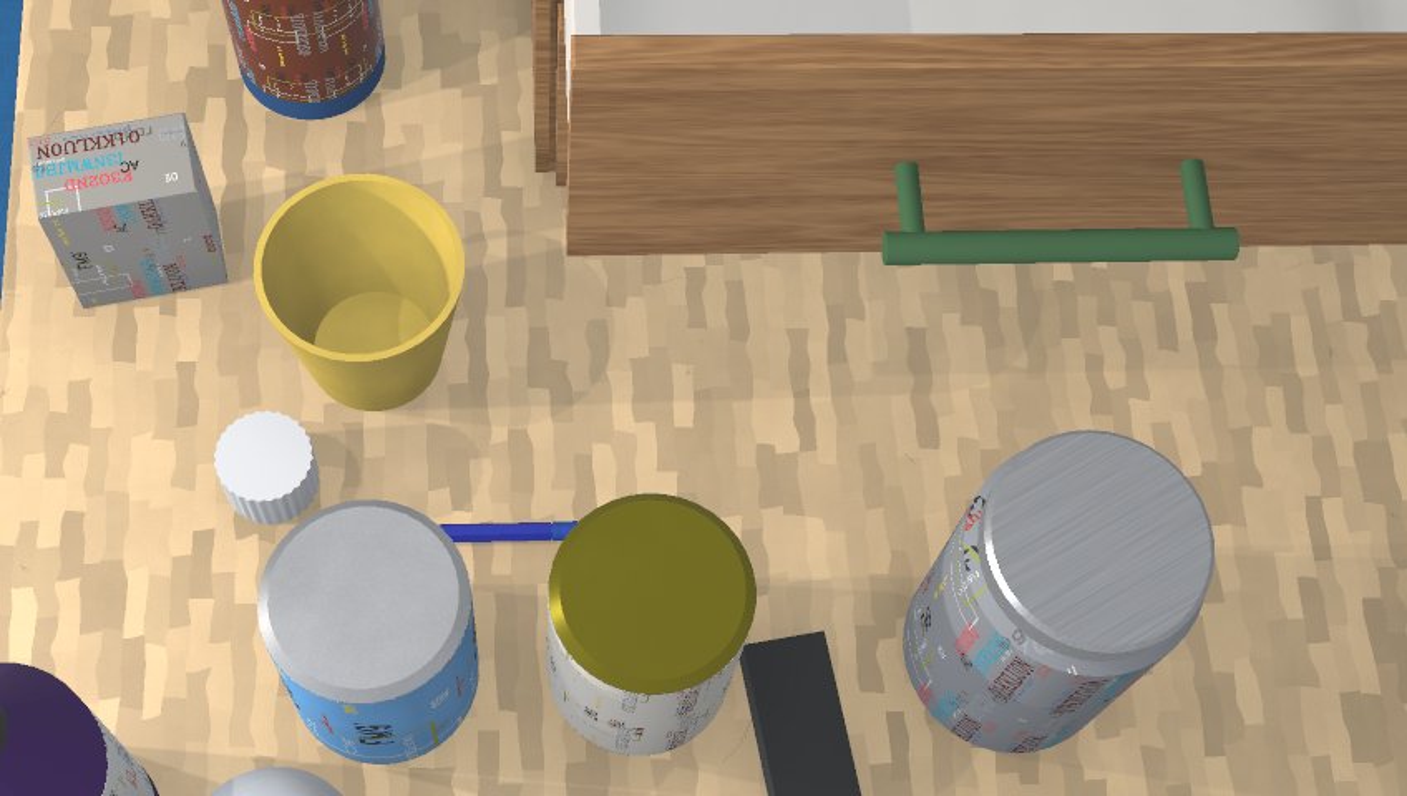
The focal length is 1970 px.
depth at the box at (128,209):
768 mm.
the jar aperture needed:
82 mm.
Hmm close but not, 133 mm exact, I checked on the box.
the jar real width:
133 mm.
